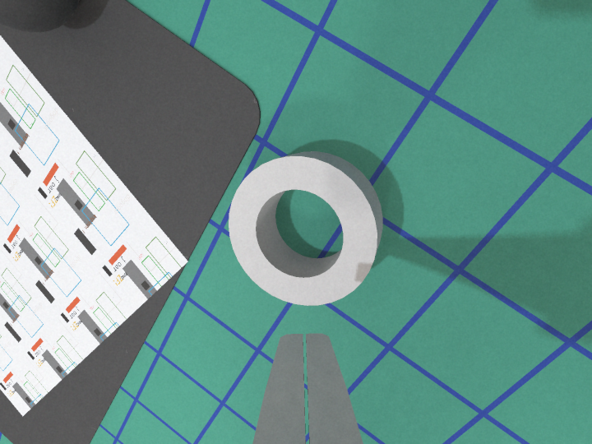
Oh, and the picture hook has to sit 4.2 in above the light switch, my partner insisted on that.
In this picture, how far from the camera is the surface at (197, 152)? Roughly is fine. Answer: 6 in
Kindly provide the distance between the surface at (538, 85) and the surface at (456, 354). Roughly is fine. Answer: 4 in
